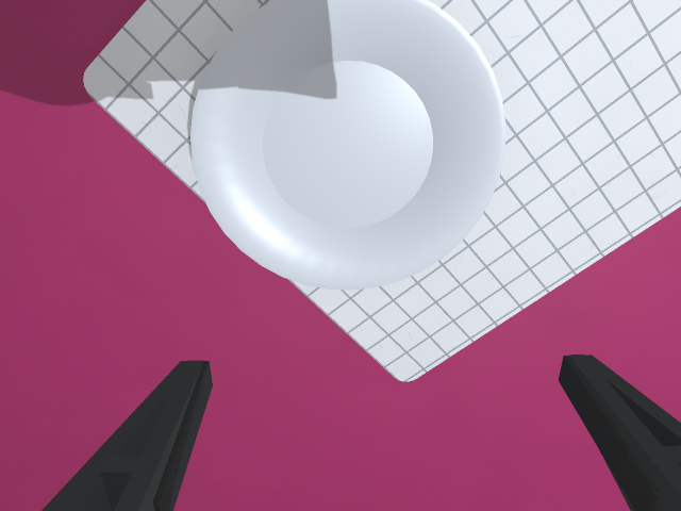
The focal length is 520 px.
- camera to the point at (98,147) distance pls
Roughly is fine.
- Looks like 11 inches.
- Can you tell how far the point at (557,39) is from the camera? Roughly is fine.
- Estimated at 11 inches.
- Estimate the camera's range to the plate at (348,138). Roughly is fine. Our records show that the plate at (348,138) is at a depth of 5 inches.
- The depth is 5 inches.
